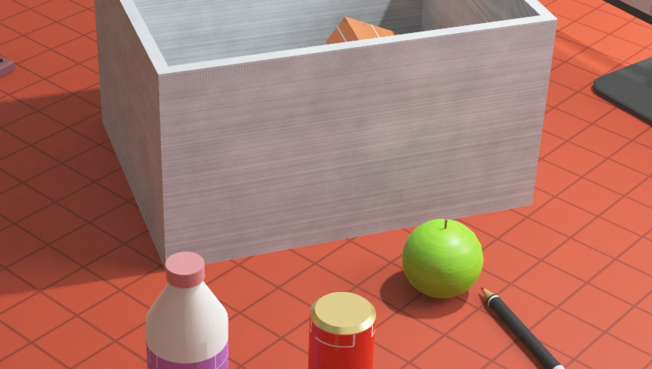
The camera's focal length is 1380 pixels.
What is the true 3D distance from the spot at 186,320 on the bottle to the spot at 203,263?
4.6 cm
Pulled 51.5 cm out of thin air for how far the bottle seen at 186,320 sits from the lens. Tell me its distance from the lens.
106.6 cm
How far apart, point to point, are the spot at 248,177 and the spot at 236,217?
4.5 cm
